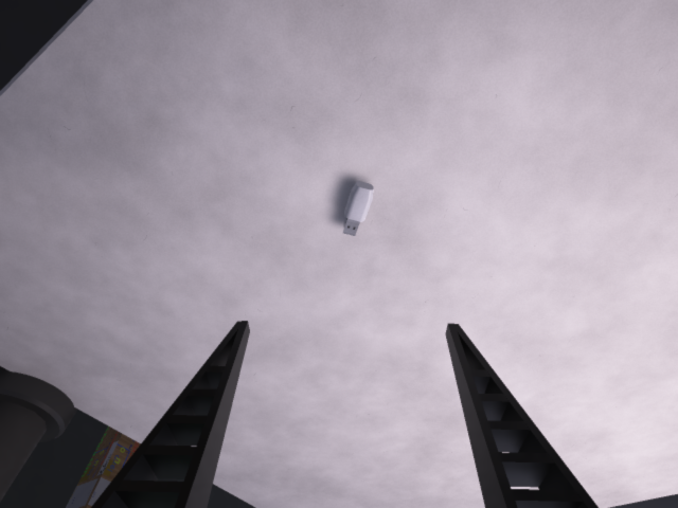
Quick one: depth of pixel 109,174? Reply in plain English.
Roughly 9 inches.
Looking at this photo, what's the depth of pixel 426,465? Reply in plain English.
Pixel 426,465 sits about 17.2 inches away.
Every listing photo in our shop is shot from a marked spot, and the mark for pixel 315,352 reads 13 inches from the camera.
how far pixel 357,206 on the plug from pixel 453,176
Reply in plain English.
I get 2.4 inches.
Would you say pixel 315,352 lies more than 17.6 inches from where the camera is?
no
